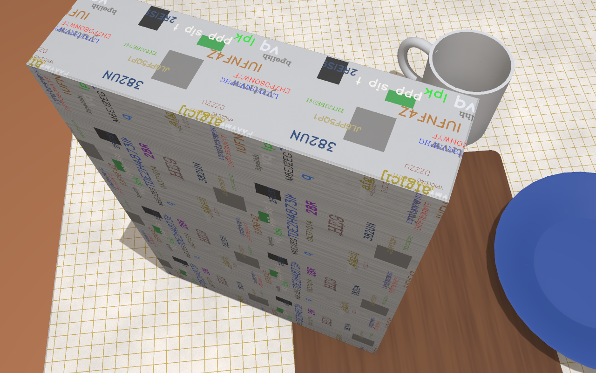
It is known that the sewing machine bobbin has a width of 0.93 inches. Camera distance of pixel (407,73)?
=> around 22.3 inches
